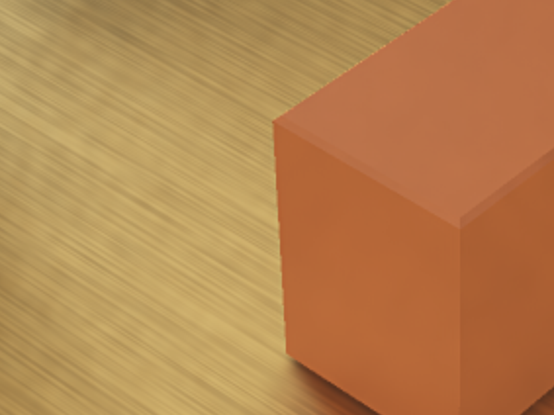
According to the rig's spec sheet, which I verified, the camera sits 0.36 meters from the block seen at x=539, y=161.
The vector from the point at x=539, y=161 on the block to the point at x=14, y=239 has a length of 0.11 meters.
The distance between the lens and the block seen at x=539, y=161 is 0.36 meters.
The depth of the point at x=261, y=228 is 0.43 meters.
